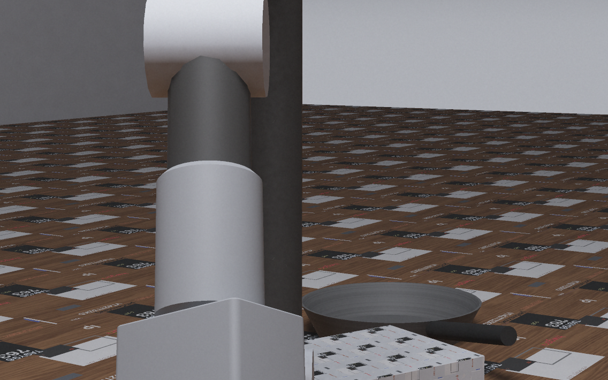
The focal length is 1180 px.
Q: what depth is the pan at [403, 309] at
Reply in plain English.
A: The pan at [403, 309] is at a depth of 1662 millimeters.
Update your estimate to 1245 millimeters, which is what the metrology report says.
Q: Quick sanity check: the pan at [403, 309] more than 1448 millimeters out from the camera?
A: no
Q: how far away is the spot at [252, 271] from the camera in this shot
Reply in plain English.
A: The z-distance from the camera to the spot at [252, 271] is 394 millimeters.
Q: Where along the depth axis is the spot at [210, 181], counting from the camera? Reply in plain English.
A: In camera coordinates, the spot at [210, 181] has a depth of 397 millimeters.
